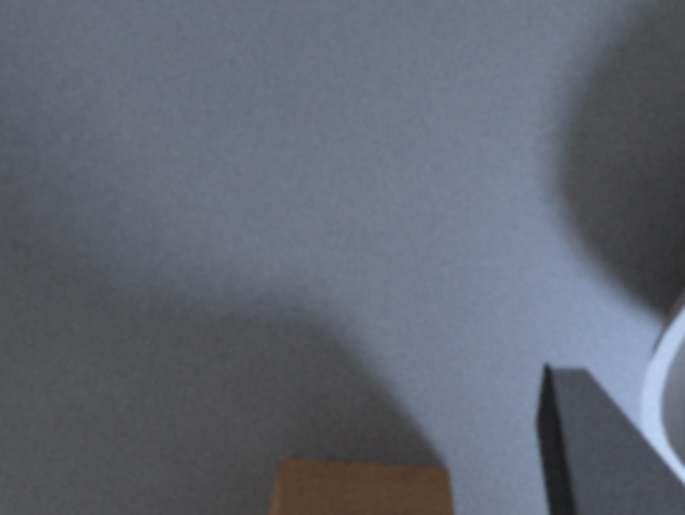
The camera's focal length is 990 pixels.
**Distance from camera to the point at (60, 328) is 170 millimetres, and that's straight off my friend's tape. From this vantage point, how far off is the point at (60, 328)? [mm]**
170 millimetres

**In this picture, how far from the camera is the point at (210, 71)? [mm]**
136 millimetres

